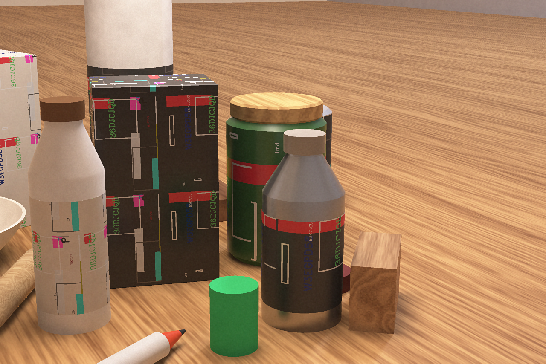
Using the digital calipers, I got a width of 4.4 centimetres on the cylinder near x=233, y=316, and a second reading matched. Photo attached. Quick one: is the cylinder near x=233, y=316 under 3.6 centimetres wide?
no
